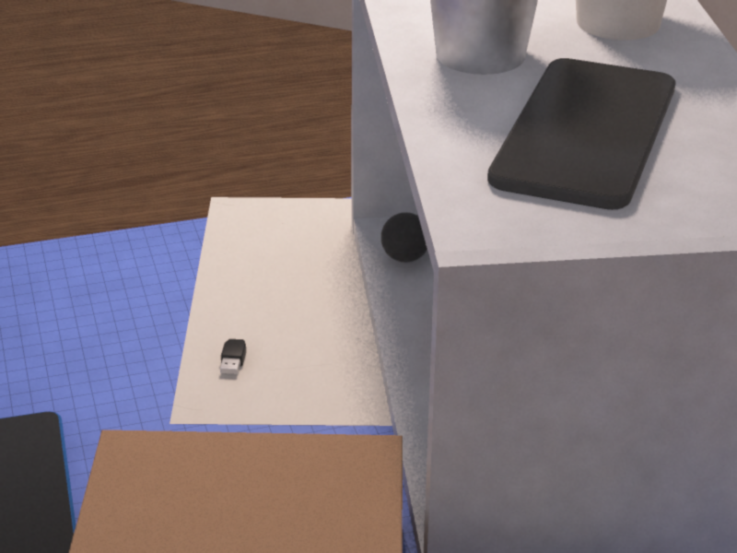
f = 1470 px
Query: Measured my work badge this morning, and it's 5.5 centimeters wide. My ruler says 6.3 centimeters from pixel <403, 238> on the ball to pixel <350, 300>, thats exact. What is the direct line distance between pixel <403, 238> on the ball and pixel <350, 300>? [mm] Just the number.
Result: 63
